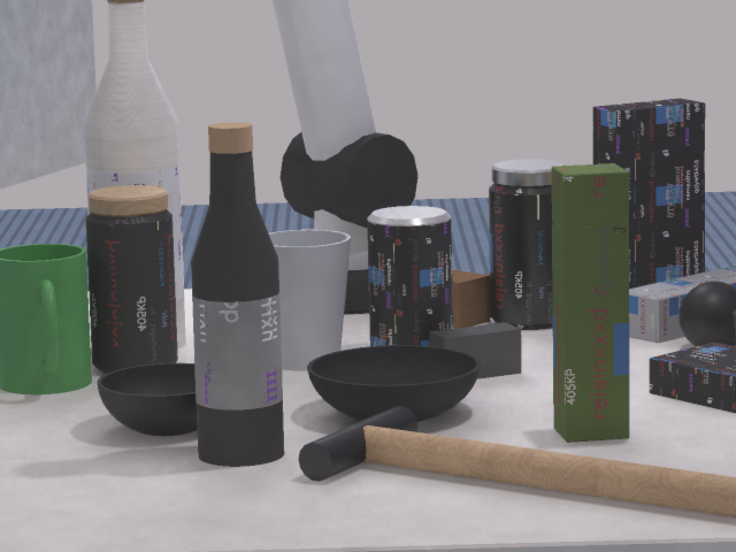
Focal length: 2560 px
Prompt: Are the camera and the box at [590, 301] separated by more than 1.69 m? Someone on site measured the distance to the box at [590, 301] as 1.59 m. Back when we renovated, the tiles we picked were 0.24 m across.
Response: Nope

